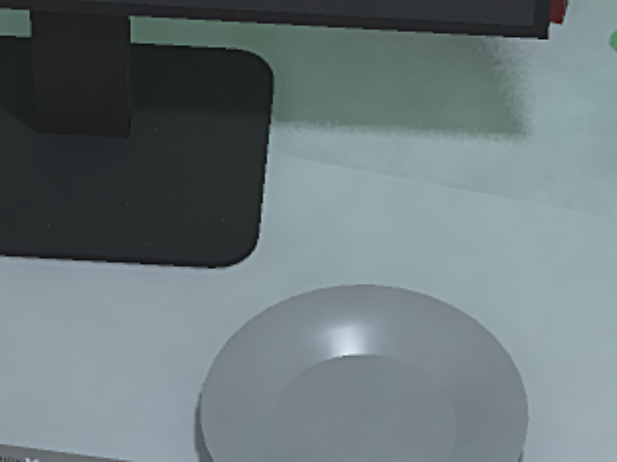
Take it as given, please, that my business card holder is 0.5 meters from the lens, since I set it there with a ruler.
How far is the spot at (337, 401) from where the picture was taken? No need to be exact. 2.4 meters
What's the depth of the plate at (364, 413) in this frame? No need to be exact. 2.4 meters
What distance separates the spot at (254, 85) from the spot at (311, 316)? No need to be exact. 0.2 meters
